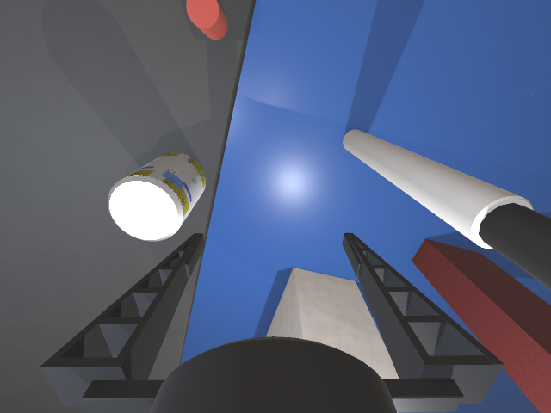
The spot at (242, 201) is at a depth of 1122 millimetres.
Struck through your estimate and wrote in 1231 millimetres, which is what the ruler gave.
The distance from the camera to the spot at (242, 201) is 1231 millimetres.
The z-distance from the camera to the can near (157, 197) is 265 millimetres.
